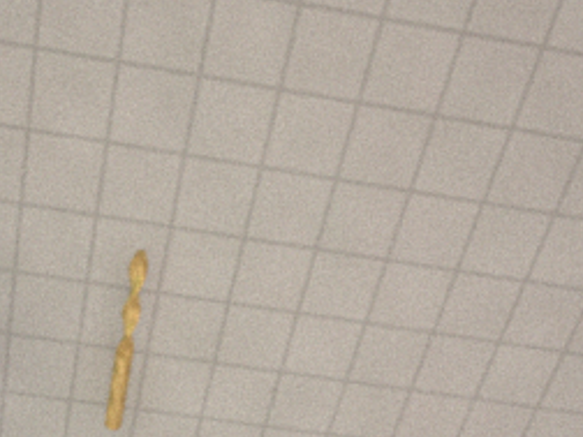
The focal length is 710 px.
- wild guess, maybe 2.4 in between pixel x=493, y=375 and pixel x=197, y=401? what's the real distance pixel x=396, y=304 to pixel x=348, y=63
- 2.7 in
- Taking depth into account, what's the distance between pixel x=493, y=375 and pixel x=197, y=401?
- 3.5 in
